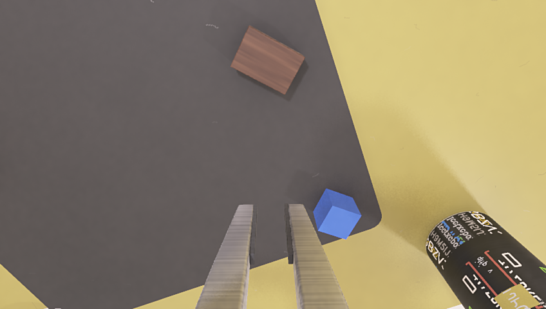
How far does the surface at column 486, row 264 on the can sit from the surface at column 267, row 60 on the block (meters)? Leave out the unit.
0.217
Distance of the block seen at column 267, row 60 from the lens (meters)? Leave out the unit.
0.193
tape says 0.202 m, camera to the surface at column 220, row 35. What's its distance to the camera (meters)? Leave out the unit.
0.202
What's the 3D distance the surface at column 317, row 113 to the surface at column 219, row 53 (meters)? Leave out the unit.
0.083
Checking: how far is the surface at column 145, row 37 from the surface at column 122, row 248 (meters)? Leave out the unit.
0.189
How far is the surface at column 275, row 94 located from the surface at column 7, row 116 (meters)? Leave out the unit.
0.198
